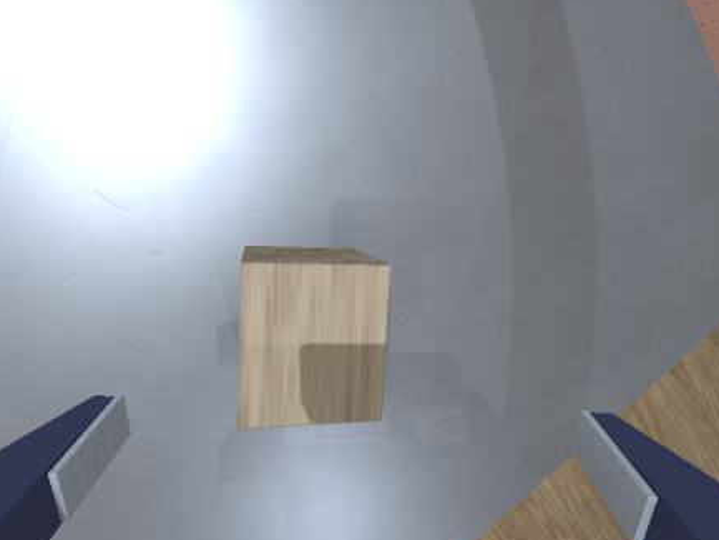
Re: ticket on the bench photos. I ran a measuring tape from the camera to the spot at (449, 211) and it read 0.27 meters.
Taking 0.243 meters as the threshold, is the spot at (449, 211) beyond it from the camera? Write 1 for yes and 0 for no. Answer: 1
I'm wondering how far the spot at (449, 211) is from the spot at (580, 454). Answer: ~0.187 meters.
